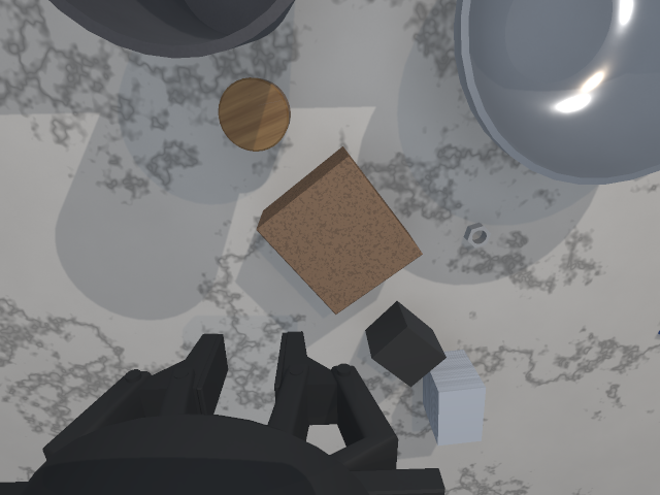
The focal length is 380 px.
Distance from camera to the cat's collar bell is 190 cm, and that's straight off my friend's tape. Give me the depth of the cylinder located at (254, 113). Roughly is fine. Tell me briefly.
The depth is 19 cm.

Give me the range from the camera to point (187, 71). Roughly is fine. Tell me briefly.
Its depth is about 20 cm.

